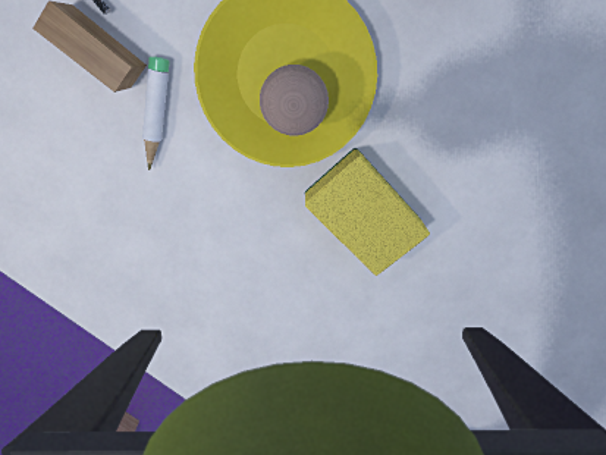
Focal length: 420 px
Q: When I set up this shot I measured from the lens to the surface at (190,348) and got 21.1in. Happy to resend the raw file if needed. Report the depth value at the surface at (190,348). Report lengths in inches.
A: 21.1
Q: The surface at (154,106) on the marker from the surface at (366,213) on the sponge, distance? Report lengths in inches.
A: 9
